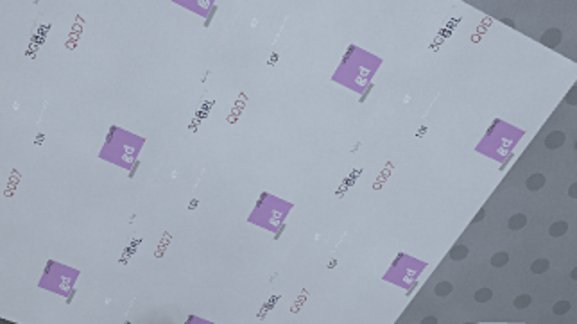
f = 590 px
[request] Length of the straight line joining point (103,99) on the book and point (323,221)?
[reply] 0.086 metres.
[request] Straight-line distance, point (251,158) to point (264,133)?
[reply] 0.009 metres.
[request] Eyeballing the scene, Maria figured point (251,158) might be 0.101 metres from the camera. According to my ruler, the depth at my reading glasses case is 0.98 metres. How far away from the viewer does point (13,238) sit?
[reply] 0.19 metres.
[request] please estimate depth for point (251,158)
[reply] 0.196 metres.
